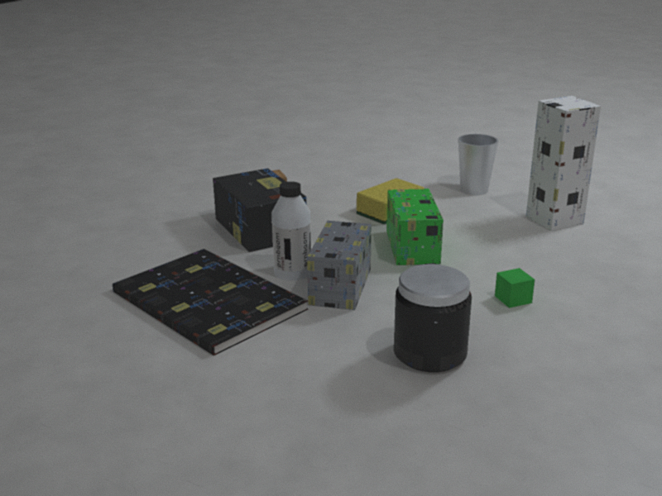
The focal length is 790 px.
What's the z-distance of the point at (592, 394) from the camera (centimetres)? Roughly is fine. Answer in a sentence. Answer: The distance from the camera to the point at (592, 394) is 89 cm.
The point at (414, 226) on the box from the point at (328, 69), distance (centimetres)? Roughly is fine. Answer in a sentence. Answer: A string stretched from the point at (414, 226) on the box to the point at (328, 69) would measure 131 cm.
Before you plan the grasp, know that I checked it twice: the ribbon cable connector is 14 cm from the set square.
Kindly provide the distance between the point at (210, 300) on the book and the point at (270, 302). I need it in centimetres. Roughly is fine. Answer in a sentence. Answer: The vector from the point at (210, 300) on the book to the point at (270, 302) has a length of 8 cm.
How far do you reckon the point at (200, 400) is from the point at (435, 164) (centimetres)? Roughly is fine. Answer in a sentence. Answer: A string stretched from the point at (200, 400) to the point at (435, 164) would measure 86 cm.
